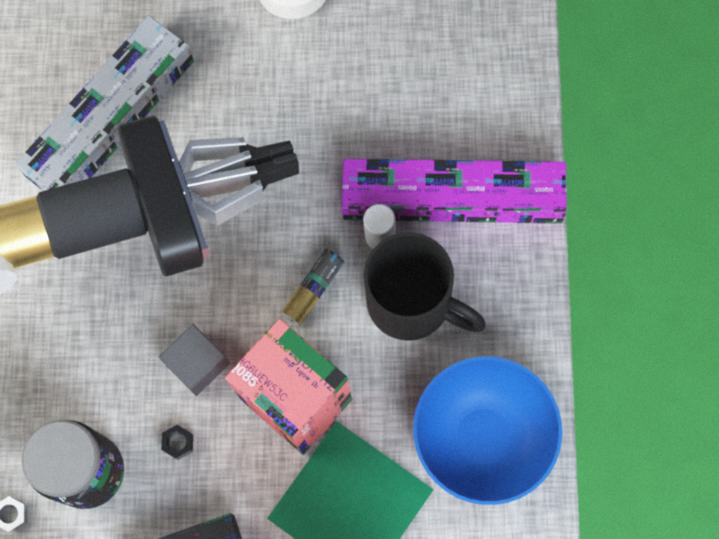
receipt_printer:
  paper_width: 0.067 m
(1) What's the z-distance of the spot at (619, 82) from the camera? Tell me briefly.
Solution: The camera is 2.233 m from the spot at (619, 82).
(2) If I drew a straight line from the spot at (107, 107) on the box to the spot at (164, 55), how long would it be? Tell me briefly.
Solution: approx 0.071 m
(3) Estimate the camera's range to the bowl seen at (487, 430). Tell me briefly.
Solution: It's about 1.182 m away.
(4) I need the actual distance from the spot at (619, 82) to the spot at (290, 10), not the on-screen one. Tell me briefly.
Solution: That's roughly 1.085 m.
